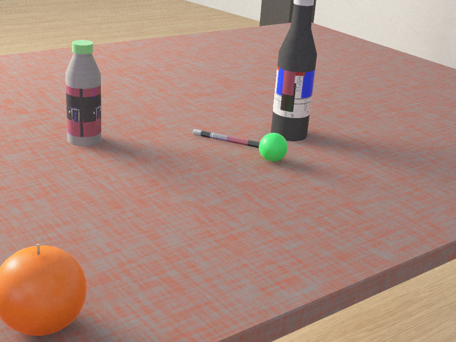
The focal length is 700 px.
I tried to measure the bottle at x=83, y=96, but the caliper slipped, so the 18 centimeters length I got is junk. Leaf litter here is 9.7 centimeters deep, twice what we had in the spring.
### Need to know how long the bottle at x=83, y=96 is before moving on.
15.7 centimeters

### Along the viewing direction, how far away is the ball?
102.1 centimeters

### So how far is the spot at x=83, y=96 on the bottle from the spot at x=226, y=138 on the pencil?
23.1 centimeters

